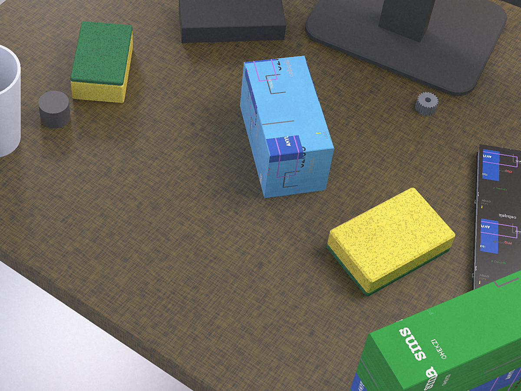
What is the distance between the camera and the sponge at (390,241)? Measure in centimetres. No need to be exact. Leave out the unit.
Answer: 110
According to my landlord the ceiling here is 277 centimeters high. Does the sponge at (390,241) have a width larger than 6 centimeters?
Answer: Yes.
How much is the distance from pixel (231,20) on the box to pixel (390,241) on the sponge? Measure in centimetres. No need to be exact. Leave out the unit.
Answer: 35
